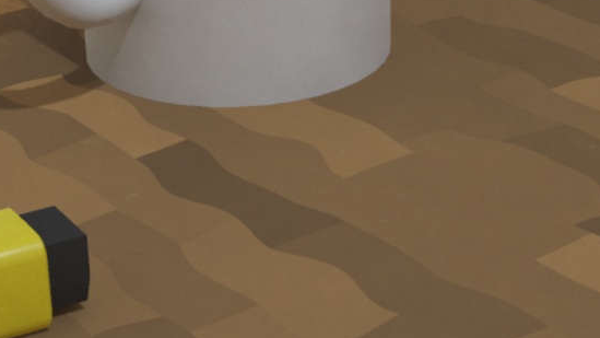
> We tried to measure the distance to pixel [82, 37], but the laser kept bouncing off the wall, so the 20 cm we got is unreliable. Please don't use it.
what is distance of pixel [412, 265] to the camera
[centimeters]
Approximately 39.2 centimeters.
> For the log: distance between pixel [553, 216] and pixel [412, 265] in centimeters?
That's roughly 3.6 centimeters.
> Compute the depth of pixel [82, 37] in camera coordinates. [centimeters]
Approximately 50.6 centimeters.
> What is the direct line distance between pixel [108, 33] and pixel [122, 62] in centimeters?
I get 0.8 centimeters.
